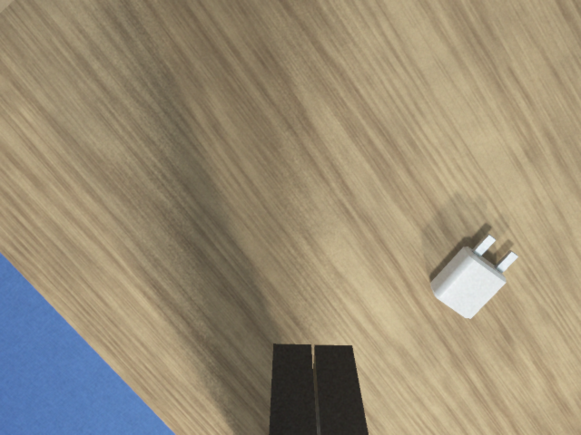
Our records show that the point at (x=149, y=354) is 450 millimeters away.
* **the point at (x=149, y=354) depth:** 450 millimeters
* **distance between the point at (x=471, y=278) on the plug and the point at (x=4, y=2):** 382 millimeters
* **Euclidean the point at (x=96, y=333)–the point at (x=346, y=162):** 253 millimeters
